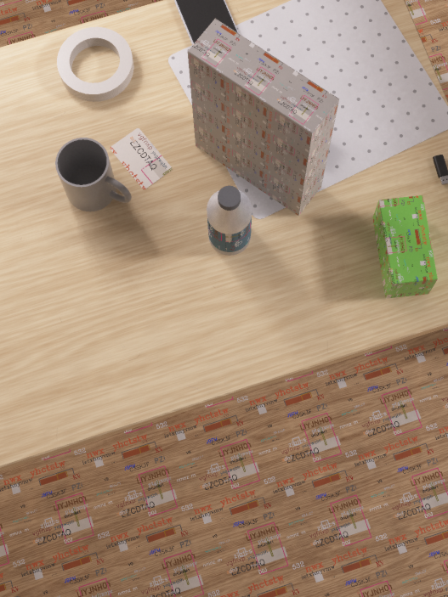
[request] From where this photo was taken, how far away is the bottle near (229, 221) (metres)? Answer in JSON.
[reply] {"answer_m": 1.41}
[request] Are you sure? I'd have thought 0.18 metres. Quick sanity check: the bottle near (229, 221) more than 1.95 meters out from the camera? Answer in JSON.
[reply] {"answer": false}
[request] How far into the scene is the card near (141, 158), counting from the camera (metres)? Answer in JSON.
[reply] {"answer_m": 1.56}
